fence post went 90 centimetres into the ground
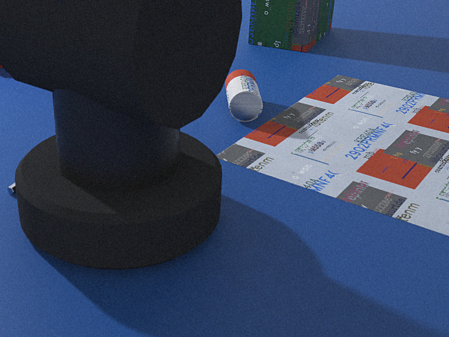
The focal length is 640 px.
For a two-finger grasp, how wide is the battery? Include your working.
Depth ≈ 49.7 cm
Endpoints: (227, 99), (258, 91)
Apparent size = √((258 − 227)² + (99 − 91)²) = 32 px
Real size = depth × apparent size / focal length = 49.7 × 32 / 640 = 2.5 cm
